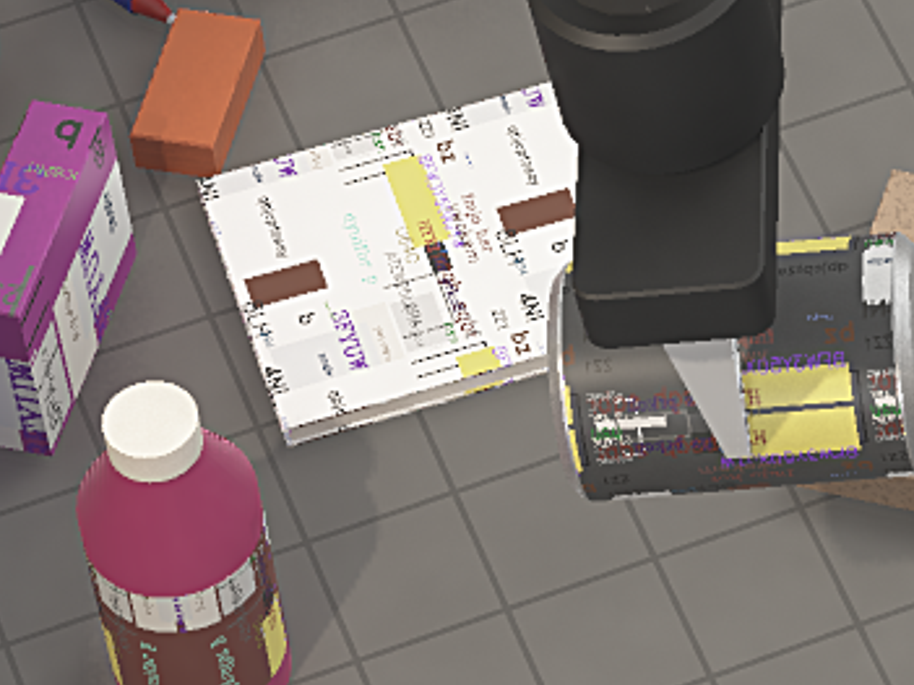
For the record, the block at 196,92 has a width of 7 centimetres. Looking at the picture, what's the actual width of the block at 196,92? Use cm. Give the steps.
Real size ≈ 7.0 cm (your figure)
So the width is 7.0 cm.
